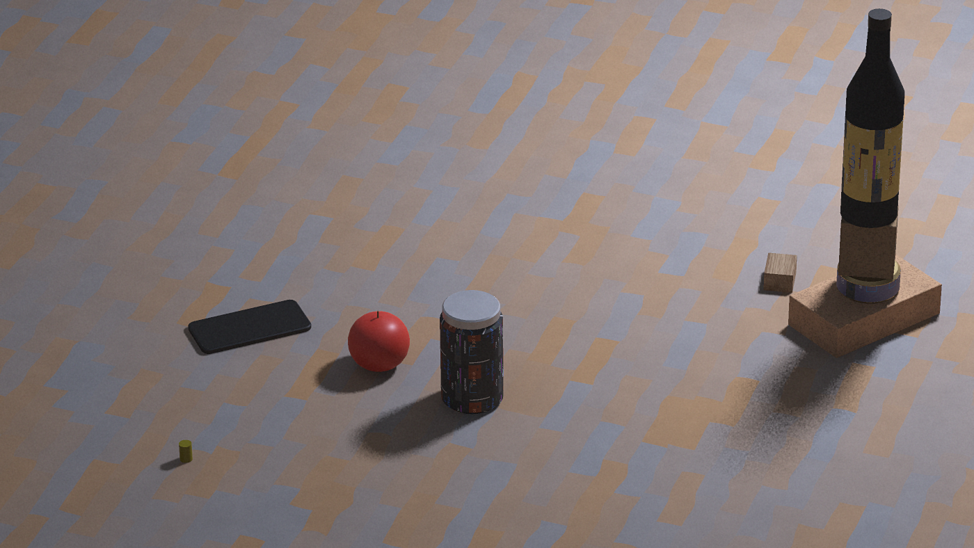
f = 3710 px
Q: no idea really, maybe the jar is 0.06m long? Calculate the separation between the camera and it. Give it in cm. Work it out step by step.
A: Real span: about 16.2 cm
Endpoints: (470, 290), (472, 413)
Apparent span = sqrt((472 - 470)^2 + (413 - 290)^2) = 123 px
Depth = focal length * real span / apparent span = 3710 * 16.2 / 123 = 488.6 cm
